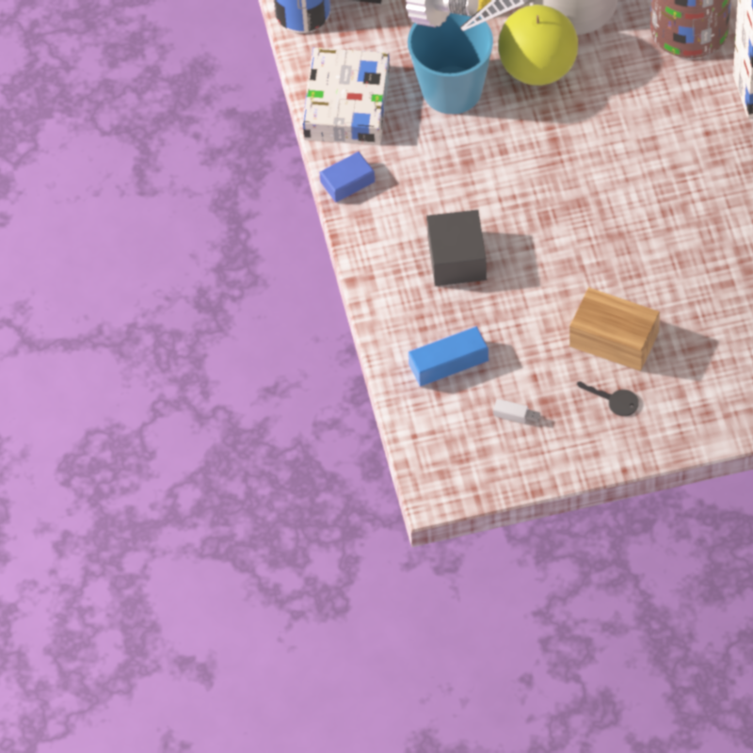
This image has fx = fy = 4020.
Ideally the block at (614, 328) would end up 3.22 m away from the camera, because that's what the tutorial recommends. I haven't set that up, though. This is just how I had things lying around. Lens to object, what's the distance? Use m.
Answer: Approx. 3.58 m
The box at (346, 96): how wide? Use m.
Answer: Approx. 0.07 m
